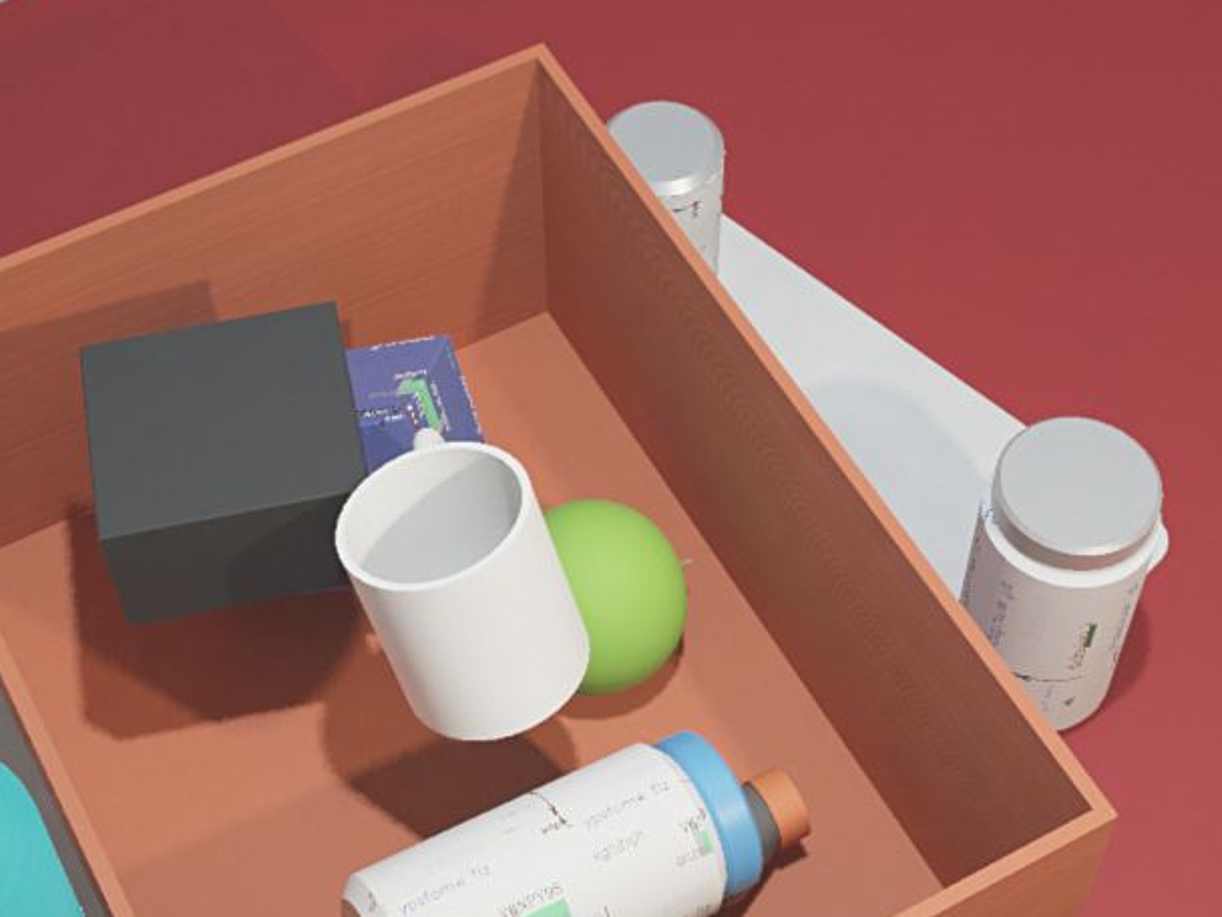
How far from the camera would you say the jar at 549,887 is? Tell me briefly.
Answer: 82.3 centimeters, roughly.
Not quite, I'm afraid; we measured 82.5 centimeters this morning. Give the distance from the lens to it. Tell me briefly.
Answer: 82.5 centimeters from the camera.
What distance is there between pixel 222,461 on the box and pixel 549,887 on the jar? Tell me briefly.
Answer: Straight line: 19.3 centimeters.
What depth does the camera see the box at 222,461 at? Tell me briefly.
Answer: That's 86.5 centimeters.
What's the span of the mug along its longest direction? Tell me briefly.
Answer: 10.6 centimeters.
